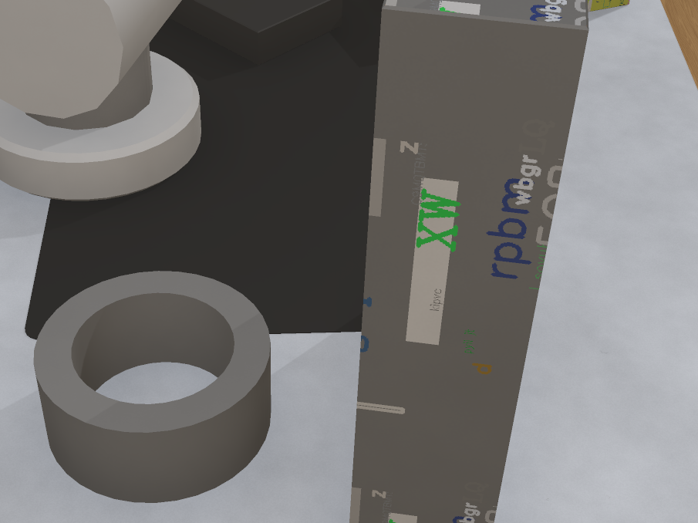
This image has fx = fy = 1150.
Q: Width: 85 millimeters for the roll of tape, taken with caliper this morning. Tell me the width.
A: 85 millimeters.
